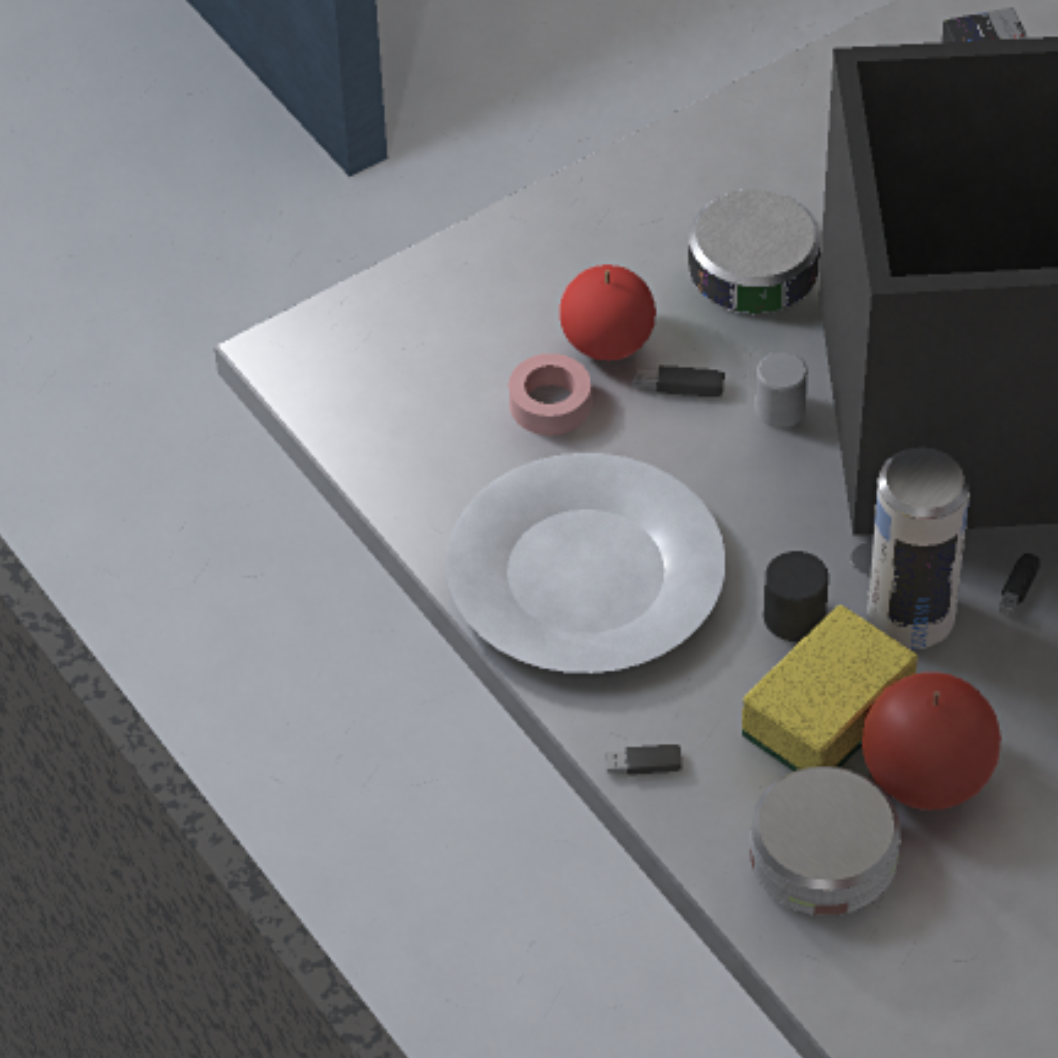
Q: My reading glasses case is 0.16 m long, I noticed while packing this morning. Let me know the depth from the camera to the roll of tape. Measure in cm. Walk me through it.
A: Physical size ~ 4.9 cm
Edge pixels: (510, 394), (589, 394)
Size in pixels = 589 - 510 = 79 px
Focal length ~ 3700 px
Depth = focal length * physical size / size in pixels = 3700 * 4.9 / 79 = 229.5 cm
